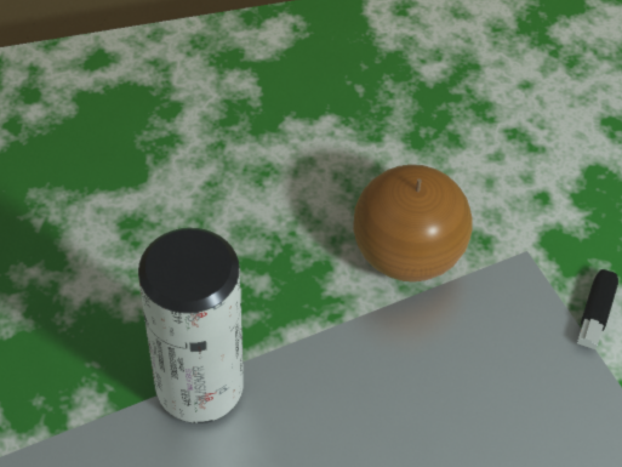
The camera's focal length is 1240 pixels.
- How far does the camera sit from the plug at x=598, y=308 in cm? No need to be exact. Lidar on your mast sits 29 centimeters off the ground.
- approx. 78 centimeters
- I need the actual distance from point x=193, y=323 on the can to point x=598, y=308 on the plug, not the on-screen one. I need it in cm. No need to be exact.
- approx. 27 centimeters
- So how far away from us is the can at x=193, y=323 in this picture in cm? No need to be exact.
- approx. 64 centimeters
